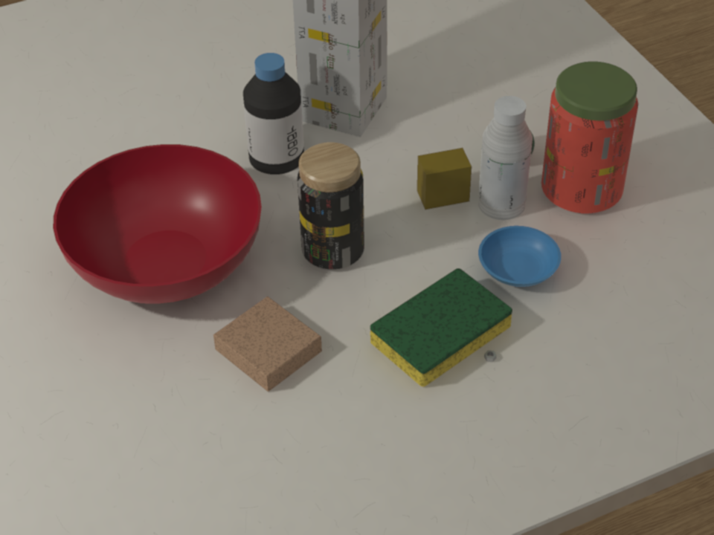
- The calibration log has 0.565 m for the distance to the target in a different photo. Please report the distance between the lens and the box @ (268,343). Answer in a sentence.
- The camera sees the box @ (268,343) at a depth of 1.2 m.
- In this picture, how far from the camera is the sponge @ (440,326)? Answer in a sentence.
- The scene depth at the sponge @ (440,326) is 1.208 m.
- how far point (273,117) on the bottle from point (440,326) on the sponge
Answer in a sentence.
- Between point (273,117) on the bottle and point (440,326) on the sponge, the distance is 0.292 m.
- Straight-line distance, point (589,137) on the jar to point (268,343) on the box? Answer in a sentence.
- Measured point to point, point (589,137) on the jar and point (268,343) on the box are 0.365 m apart.
